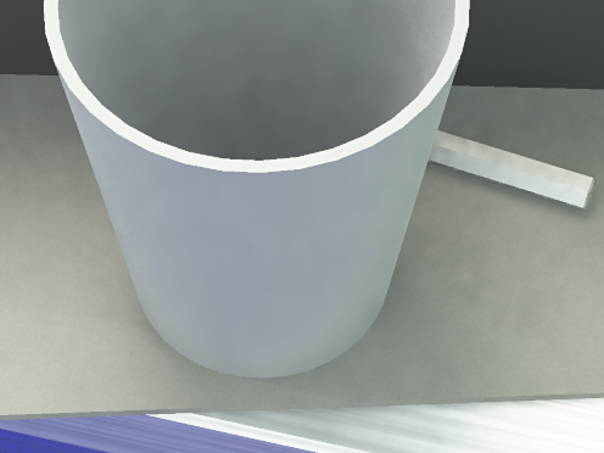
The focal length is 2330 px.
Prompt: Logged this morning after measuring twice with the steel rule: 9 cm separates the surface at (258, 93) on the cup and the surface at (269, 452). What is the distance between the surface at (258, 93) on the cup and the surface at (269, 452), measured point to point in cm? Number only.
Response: 9

